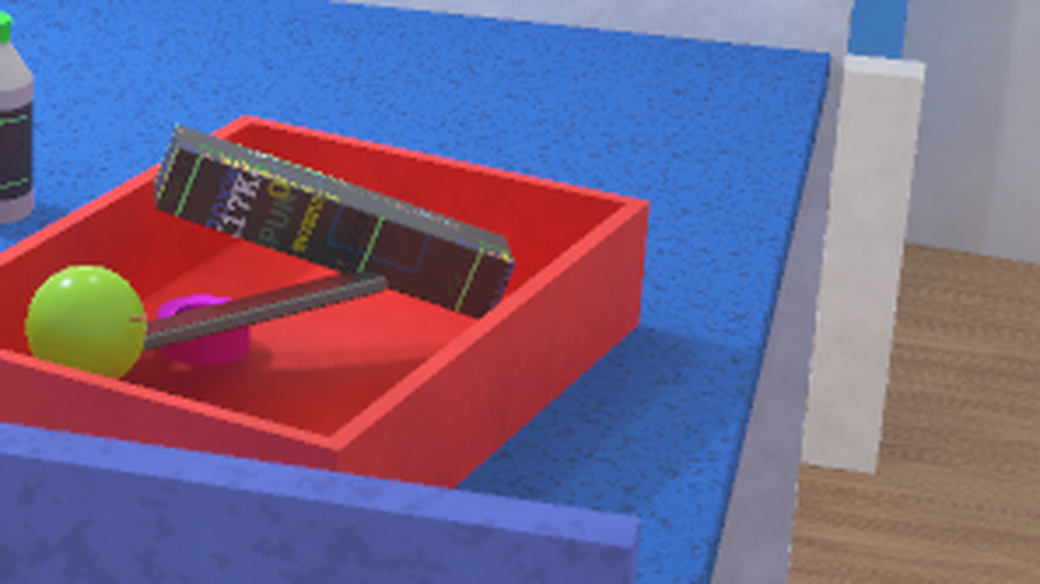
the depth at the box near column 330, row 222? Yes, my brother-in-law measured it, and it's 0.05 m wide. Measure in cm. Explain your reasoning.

Real span ≈ 5.0 cm (as stated)
Edges: (321, 262), (348, 183)
Span in the image = √((348 − 321)² + (262 − 183)²) = 83 px
Focal length ≈ 2910 px
Depth = focal length × real span / span in the image = 2910 × 5.0 / 83 = 175.3 cm
